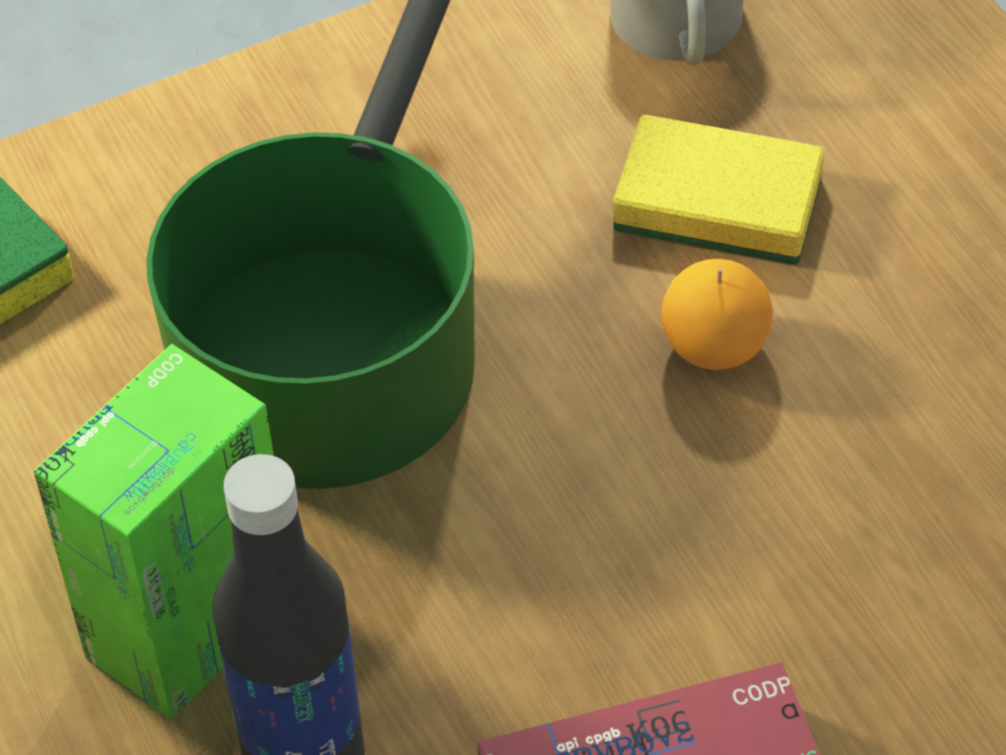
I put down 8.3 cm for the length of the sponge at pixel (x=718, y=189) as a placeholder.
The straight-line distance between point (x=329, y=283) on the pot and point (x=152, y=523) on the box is 31.1 cm.
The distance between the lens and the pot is 150.1 cm.
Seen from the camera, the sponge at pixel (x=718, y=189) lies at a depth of 150.6 cm.
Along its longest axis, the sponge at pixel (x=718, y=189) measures 10.9 cm.
